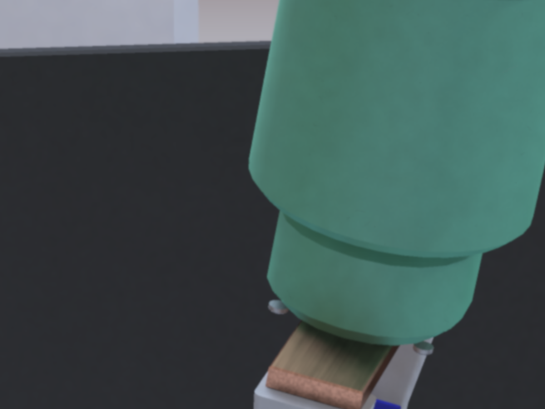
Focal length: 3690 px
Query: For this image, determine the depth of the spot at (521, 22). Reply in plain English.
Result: Relative to the camera, the spot at (521, 22) sits at a depth of 861 mm.
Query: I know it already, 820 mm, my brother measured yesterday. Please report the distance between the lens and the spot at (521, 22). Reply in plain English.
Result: The distance between the lens and the spot at (521, 22) is 820 mm.
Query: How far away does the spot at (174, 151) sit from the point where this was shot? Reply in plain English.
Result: In camera coordinates, the spot at (174, 151) has a depth of 1029 mm.
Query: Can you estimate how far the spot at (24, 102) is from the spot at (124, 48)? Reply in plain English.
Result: As the crow flies, the spot at (124, 48) to the spot at (24, 102) is 31 mm.
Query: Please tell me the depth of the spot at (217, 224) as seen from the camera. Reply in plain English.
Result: The z-distance from the camera to the spot at (217, 224) is 1036 mm.
